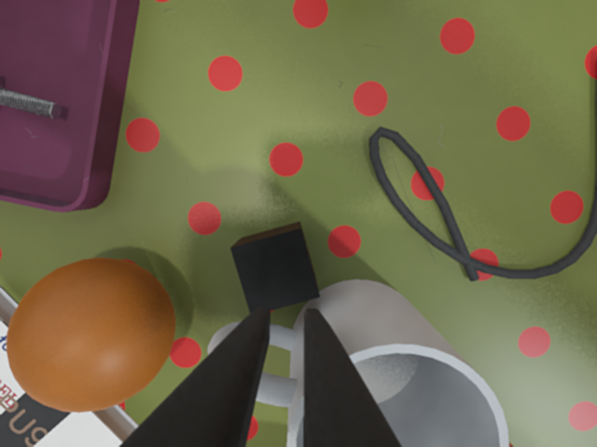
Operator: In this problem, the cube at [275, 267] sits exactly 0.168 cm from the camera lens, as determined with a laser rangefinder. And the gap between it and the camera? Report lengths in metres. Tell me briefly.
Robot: I think there's been a mix-up: it looks like 0.168 meters, not 0.168 cm.
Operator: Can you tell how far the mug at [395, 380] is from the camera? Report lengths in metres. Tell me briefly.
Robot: That's 0.203 meters.
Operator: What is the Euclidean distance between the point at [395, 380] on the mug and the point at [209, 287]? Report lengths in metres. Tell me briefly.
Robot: Roughly 0.114 meters.
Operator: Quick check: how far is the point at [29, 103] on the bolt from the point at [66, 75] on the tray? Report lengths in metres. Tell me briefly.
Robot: About 0.024 meters apart.
